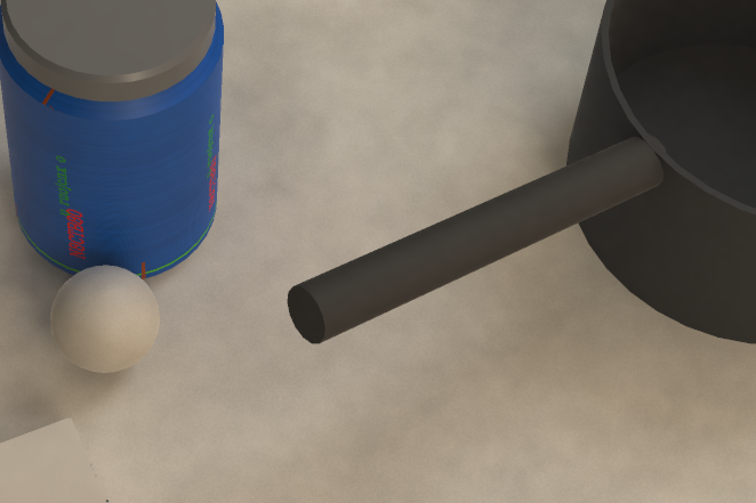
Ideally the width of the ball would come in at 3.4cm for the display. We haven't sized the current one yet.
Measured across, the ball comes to 4.2cm.
